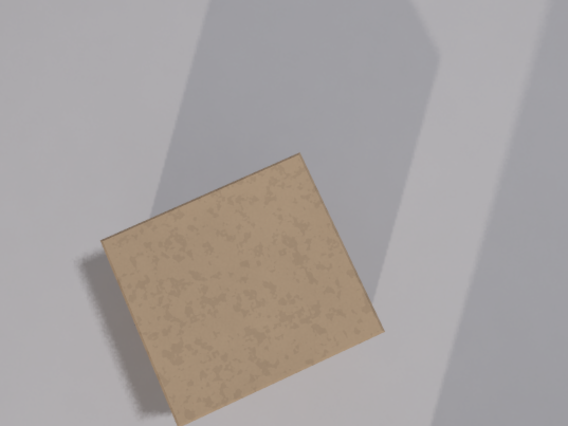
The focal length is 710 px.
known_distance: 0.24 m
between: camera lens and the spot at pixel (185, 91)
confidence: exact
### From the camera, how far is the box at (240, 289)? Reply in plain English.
That's 0.18 m.

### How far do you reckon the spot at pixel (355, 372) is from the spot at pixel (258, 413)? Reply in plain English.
I get 0.033 m.

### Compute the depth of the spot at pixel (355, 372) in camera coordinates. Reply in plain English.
Depth: 0.223 m.

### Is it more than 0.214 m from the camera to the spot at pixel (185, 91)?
Yep.

